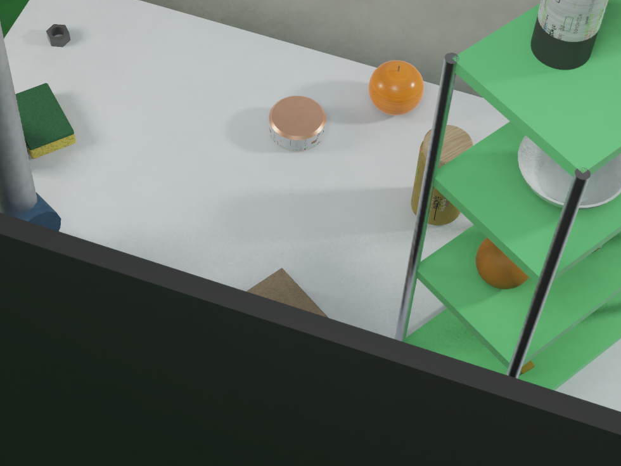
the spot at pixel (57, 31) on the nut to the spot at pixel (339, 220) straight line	0.562 metres
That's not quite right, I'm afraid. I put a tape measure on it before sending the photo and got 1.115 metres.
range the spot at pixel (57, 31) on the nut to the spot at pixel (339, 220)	1.115 metres
